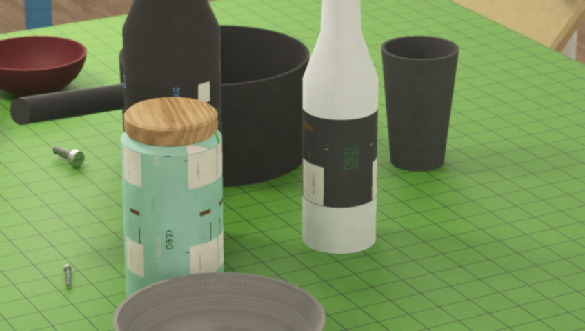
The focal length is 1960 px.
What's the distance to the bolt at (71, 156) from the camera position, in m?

Along the camera's viewing axis, the bolt at (71, 156) is 1.74 m out.

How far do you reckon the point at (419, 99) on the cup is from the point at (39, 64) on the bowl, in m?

Between the point at (419, 99) on the cup and the point at (39, 64) on the bowl, the distance is 0.45 m.

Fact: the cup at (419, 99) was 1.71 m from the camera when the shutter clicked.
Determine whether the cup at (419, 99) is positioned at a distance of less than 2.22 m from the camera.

yes

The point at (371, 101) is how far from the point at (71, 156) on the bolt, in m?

The Euclidean distance from the point at (71, 156) on the bolt to the point at (371, 101) measures 0.33 m.

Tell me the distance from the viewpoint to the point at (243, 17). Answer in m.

Seen from the camera, the point at (243, 17) lies at a depth of 2.16 m.

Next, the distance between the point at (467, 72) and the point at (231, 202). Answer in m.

The distance from the point at (467, 72) to the point at (231, 202) is 0.41 m.

